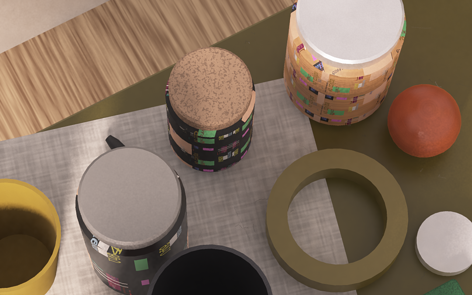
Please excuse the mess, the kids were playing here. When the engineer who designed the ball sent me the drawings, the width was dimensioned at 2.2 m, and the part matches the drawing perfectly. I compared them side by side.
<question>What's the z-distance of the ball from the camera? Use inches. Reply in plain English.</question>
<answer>Roughly 45.3 inches from the viewpoint.</answer>
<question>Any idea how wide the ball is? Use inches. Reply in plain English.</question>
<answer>2.2 m can't be right. It looks like about 2.2 inches.</answer>
